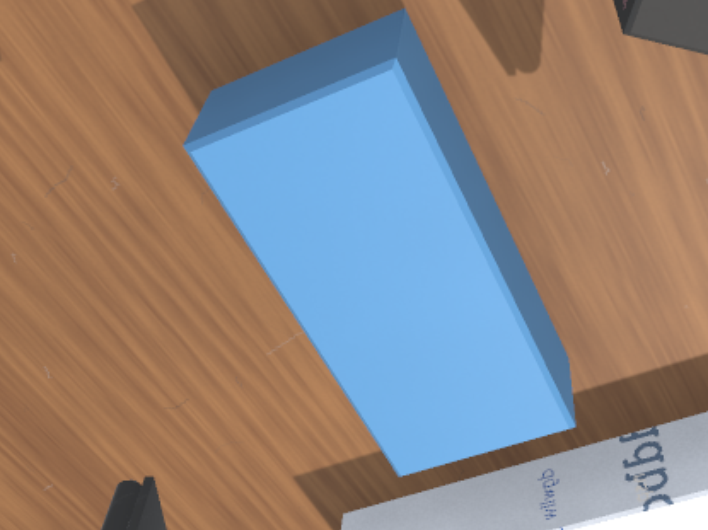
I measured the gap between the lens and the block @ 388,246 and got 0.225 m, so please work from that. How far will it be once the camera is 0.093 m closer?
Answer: 0.132 m.
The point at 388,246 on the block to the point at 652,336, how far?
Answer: 0.09 m.
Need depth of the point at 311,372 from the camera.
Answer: 0.289 m.
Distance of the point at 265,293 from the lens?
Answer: 0.275 m.
